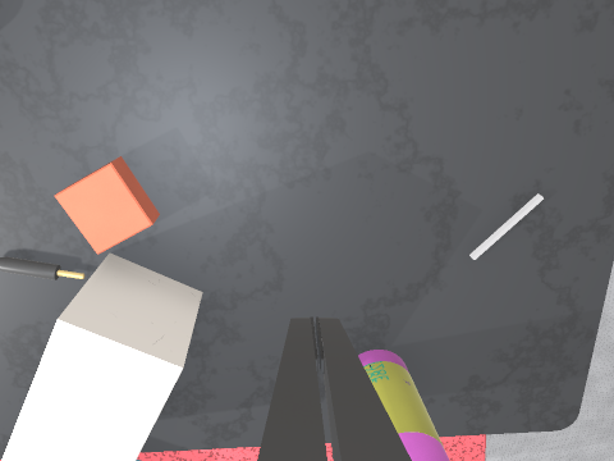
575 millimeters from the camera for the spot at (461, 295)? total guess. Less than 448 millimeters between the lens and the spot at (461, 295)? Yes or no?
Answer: Yes
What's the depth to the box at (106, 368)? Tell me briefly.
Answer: Roughly 246 millimeters.
